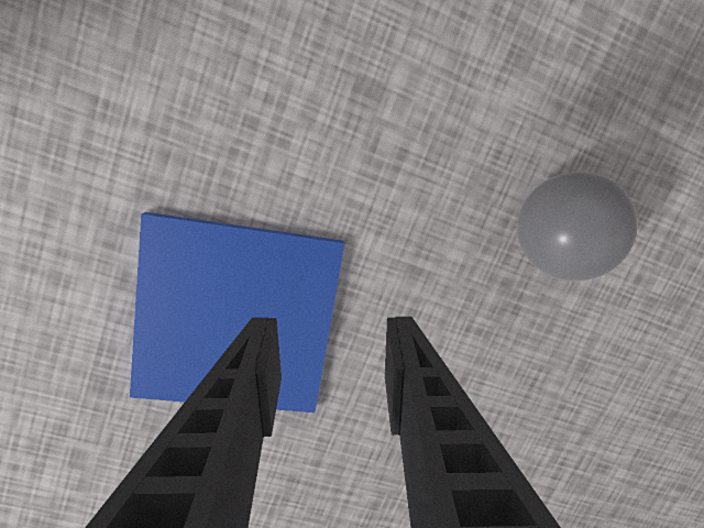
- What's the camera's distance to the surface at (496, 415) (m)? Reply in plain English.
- It's roughly 0.233 m from the lens.
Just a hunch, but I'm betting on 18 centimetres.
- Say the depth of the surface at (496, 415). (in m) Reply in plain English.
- 0.233 m from the camera.
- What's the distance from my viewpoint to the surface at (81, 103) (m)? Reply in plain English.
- The depth is 0.173 m.
